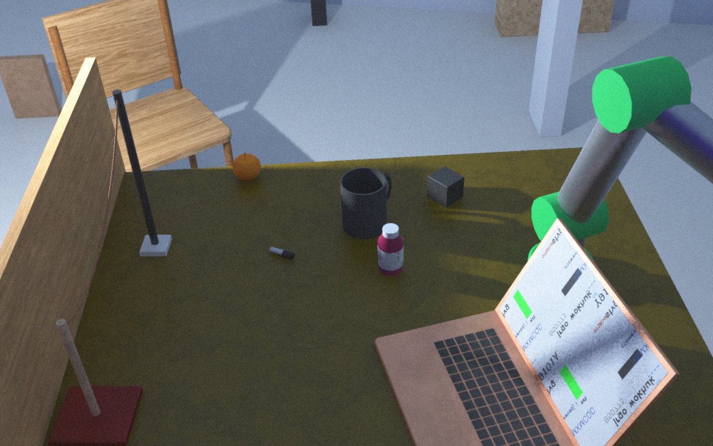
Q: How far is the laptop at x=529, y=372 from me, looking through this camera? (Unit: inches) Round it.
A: approx. 51 inches
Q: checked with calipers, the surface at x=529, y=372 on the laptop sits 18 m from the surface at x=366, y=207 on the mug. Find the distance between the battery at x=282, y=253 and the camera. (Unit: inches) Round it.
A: approx. 61 inches
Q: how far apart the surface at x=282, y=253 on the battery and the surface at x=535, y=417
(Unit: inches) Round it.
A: approx. 23 inches
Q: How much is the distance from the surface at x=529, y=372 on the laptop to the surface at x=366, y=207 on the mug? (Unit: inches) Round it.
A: I think there's been a mix-up: it looks like 18 inches, not 18 m.
